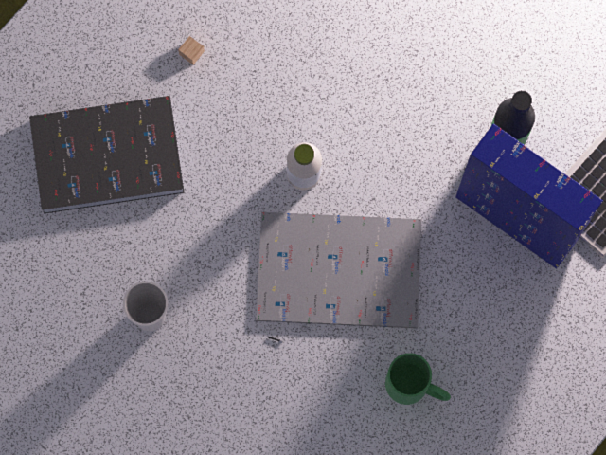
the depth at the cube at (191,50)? 3.42 meters
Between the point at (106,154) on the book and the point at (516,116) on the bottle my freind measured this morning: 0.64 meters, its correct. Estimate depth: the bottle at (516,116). 3.25 meters
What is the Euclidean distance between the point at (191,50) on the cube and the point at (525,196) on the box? 0.62 meters
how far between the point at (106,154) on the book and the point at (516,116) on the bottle 0.64 meters
